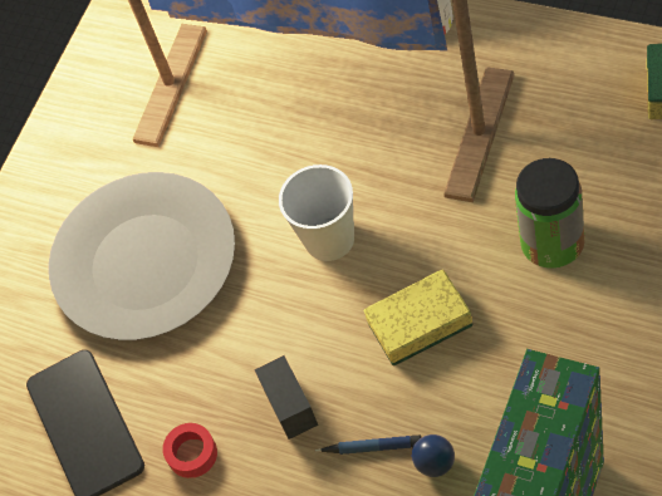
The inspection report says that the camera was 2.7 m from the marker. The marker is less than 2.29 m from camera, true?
No
